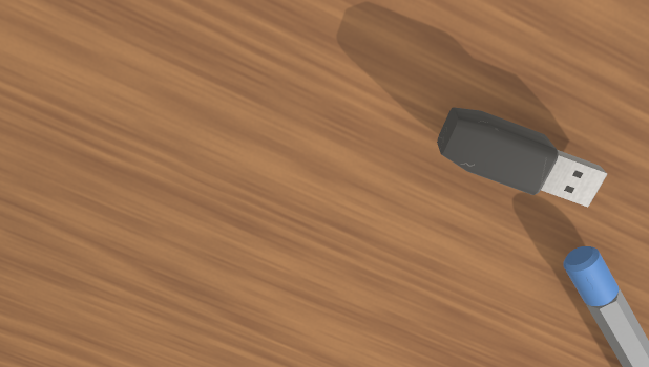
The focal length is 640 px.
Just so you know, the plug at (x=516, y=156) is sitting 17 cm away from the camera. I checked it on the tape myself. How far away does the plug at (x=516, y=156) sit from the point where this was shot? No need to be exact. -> 17 cm.
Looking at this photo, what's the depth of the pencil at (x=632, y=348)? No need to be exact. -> 20 cm.
